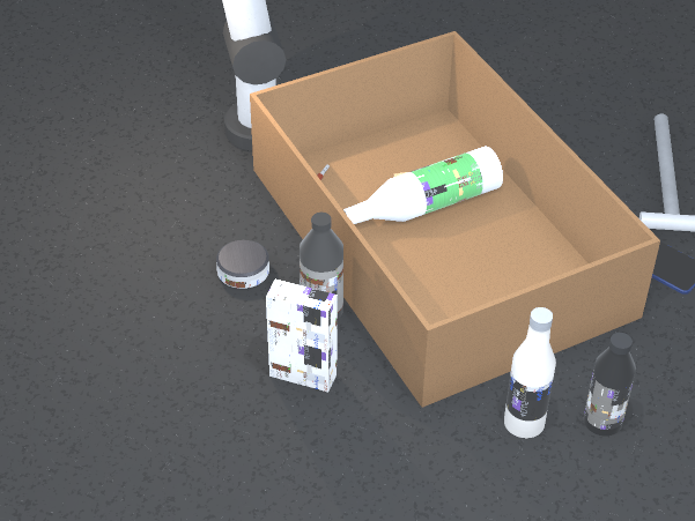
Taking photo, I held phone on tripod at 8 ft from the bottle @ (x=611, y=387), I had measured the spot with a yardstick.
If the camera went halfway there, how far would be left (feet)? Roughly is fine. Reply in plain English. That would be 4 ft.
